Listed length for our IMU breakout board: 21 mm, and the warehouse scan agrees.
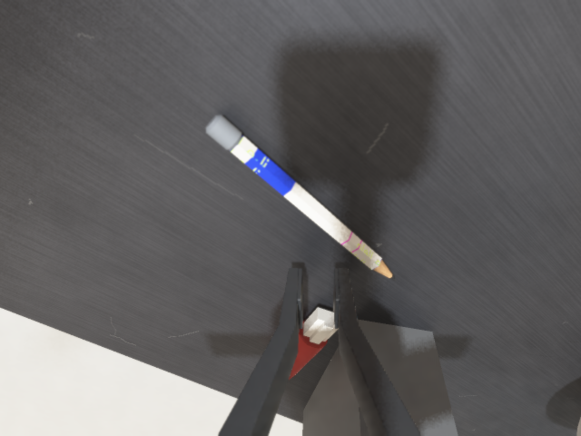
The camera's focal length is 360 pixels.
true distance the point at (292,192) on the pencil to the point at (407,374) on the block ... 102 mm
